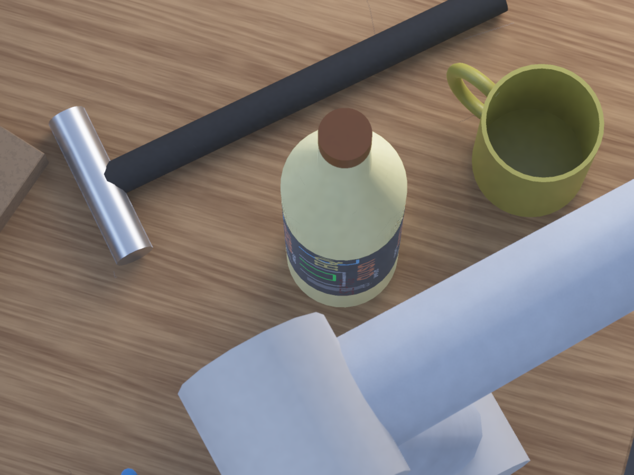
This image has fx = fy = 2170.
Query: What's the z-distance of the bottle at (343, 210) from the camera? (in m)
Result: 1.261
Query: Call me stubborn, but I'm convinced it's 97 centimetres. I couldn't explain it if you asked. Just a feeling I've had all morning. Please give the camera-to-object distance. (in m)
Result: 1.261
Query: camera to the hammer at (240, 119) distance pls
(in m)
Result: 1.475
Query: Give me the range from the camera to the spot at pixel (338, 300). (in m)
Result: 1.449
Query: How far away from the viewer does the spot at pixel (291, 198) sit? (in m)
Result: 1.285
